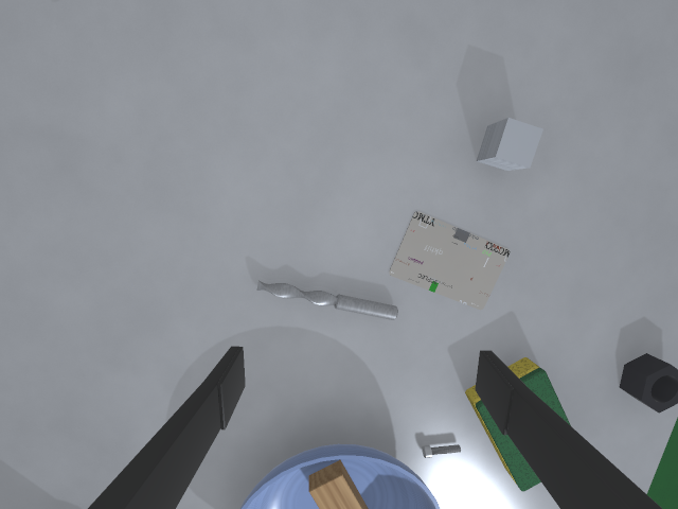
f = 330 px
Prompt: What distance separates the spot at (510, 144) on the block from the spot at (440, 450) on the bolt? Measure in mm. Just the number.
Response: 251

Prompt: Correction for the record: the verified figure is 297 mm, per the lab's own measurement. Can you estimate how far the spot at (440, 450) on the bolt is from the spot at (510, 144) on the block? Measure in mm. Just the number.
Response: 297

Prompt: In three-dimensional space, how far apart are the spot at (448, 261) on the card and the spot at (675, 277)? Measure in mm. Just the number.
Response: 240

